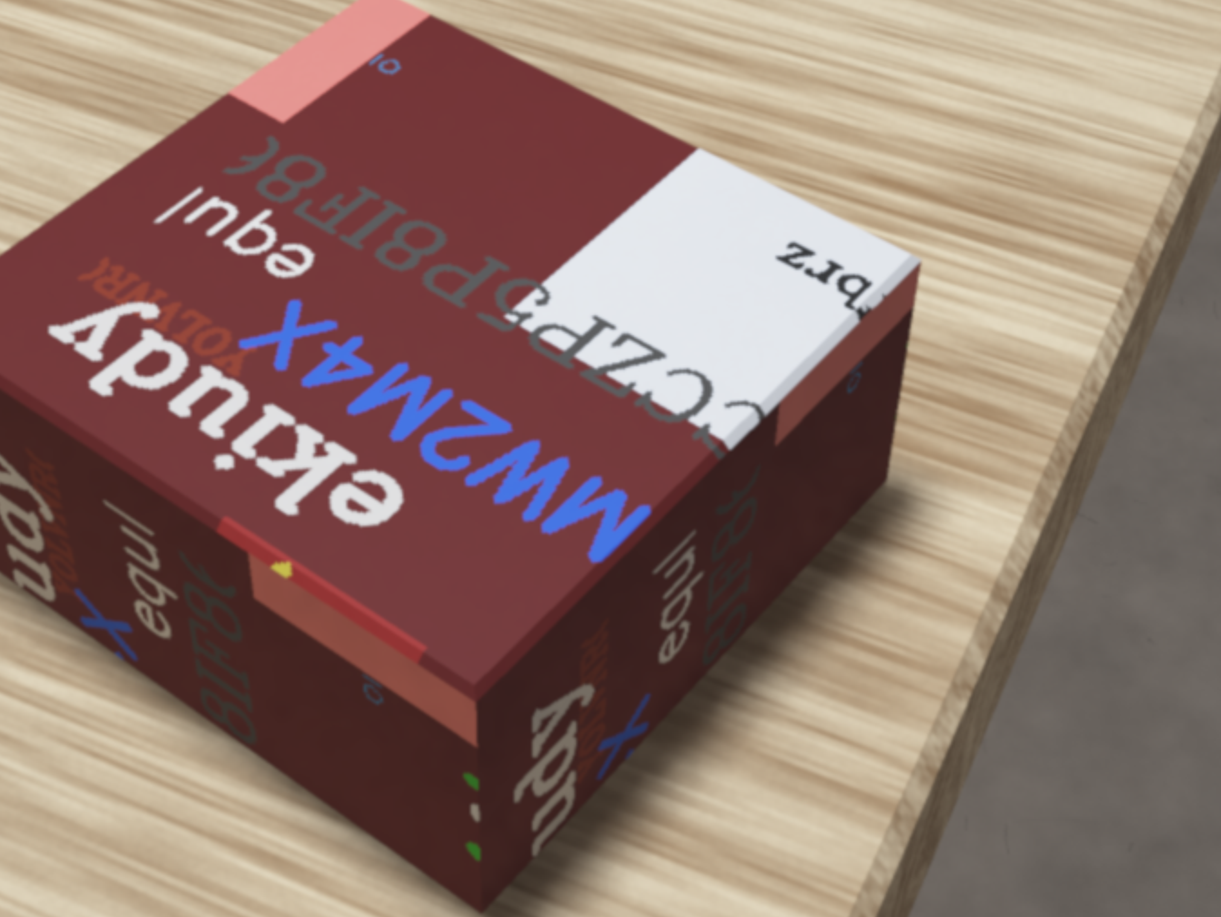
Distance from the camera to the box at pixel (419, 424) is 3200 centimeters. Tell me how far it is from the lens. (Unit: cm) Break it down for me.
3200 centimeters can't be right, so I'll go by the picture.
Real span ≈ 7.5 cm
Opposite edges: (117, 173), (751, 622)
Apparent span = √((751 − 117)² + (622 − 173)²) = 777 px
Focal length ≈ 2400 px
Depth = focal length × real span / apparent span = 2400 × 7.5 / 777 = 23.2 cm
